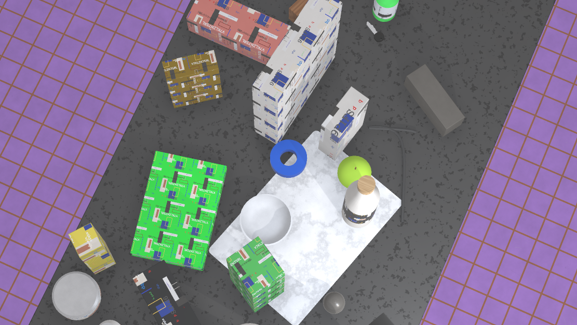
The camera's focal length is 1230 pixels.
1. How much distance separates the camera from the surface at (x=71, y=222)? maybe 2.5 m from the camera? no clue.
3.07 m
